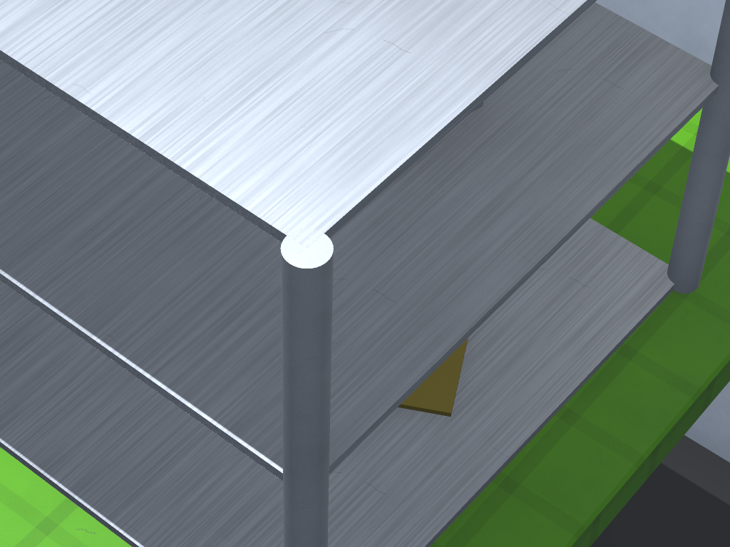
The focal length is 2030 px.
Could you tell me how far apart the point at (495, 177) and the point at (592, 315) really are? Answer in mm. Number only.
162
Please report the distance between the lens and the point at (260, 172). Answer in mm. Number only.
703
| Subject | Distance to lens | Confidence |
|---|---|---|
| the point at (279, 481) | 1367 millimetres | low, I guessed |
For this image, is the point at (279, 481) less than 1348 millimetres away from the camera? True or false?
True.
